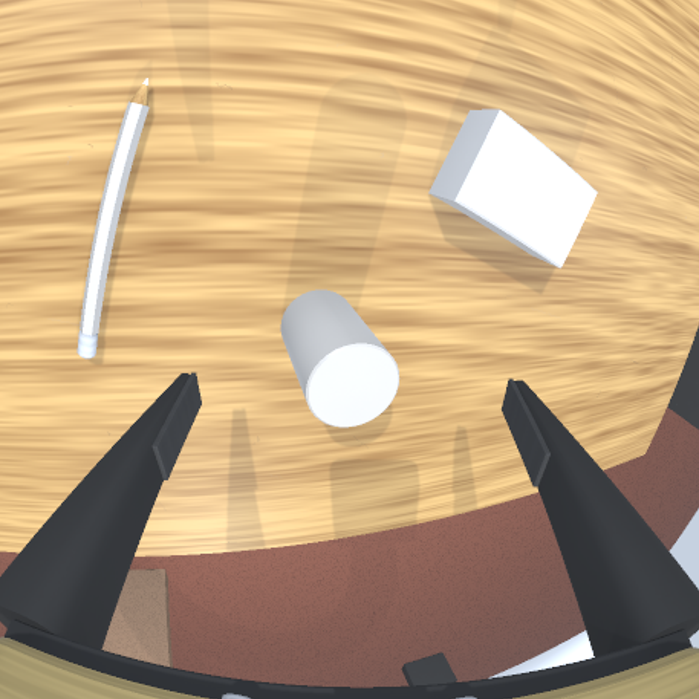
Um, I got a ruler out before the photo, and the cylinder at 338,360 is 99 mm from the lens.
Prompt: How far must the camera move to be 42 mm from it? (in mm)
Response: 57 mm.

